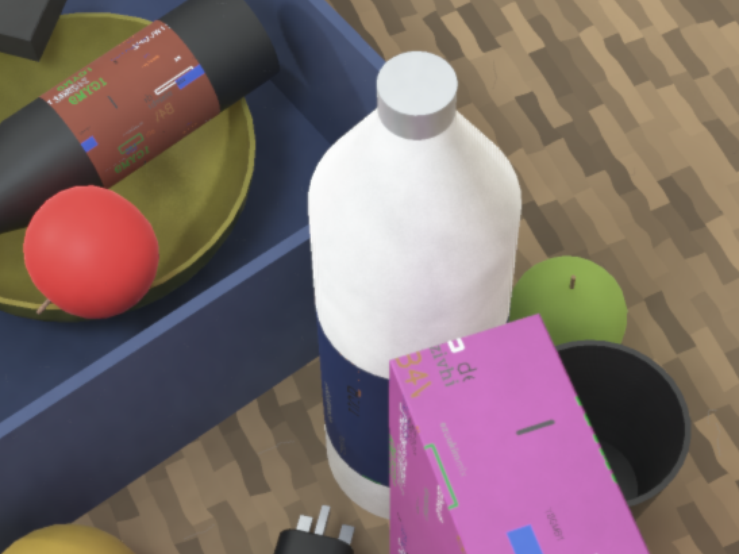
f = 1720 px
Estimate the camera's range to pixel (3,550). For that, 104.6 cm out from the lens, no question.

104.6 cm

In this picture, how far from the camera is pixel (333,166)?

84.4 cm

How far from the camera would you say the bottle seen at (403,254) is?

82.5 cm

